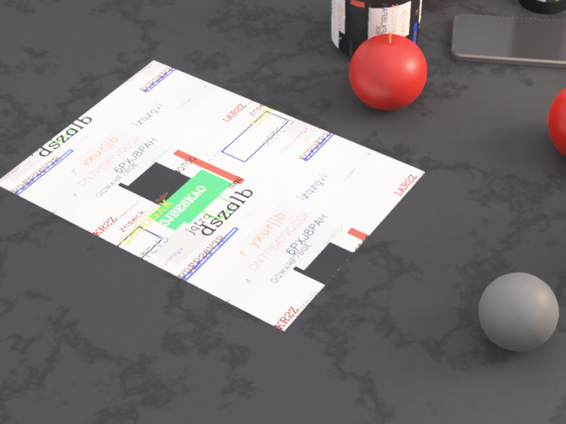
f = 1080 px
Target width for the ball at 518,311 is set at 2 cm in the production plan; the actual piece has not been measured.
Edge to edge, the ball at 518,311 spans 5 cm.
